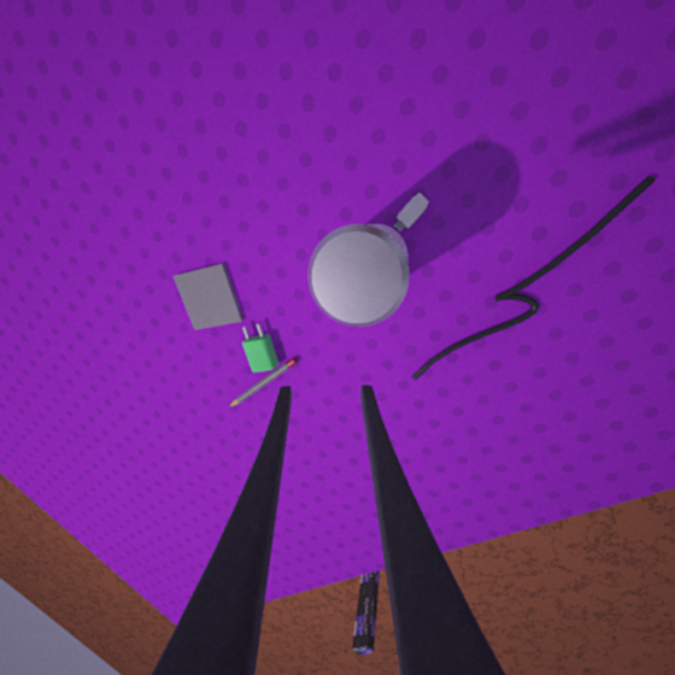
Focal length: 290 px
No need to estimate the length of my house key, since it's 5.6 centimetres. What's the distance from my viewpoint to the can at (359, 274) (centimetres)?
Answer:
Roughly 18.4 centimetres.
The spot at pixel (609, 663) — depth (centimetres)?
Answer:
I'd estimate 139.9 centimetres.
